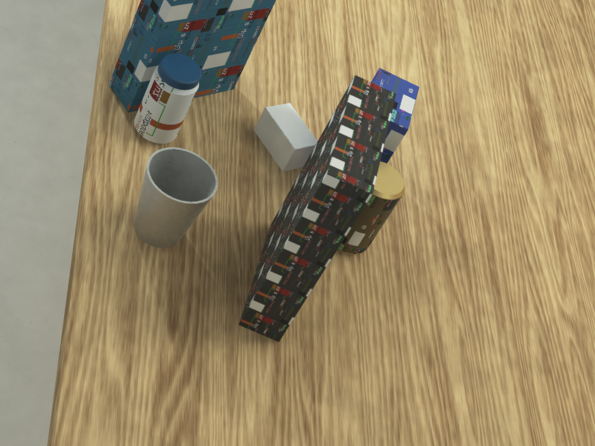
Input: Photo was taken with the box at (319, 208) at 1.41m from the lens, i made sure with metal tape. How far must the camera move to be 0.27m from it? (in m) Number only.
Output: 1.14
